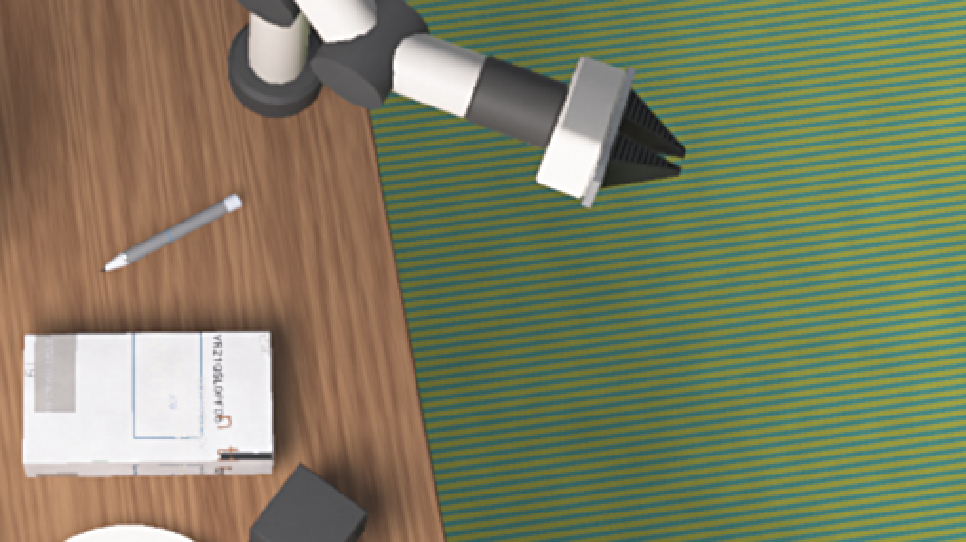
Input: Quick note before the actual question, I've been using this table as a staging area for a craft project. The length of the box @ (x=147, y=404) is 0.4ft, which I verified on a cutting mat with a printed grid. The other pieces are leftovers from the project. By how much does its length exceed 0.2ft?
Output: 0.2ft
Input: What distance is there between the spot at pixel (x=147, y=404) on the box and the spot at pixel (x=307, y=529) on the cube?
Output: 0.3ft
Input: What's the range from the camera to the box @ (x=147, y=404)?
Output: 4.7ft
